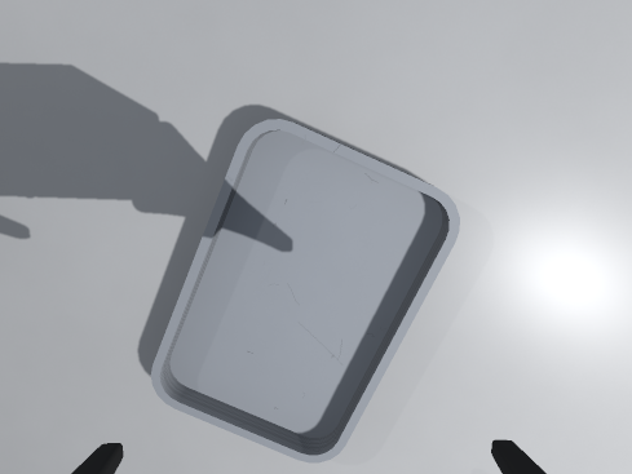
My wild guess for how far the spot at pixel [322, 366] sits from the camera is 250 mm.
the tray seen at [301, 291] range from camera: 196 mm
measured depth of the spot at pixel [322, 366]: 204 mm
